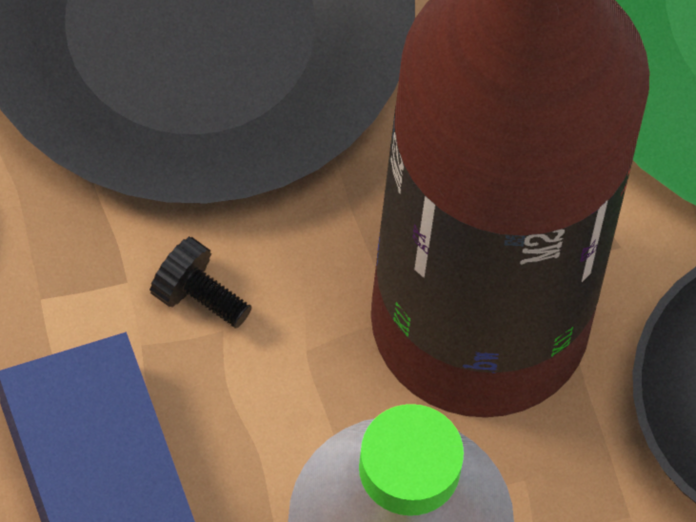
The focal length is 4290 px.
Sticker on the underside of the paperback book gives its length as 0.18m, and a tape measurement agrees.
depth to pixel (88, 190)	1.49m
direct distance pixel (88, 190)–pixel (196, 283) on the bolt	0.06m
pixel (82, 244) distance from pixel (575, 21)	0.29m
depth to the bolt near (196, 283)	1.46m
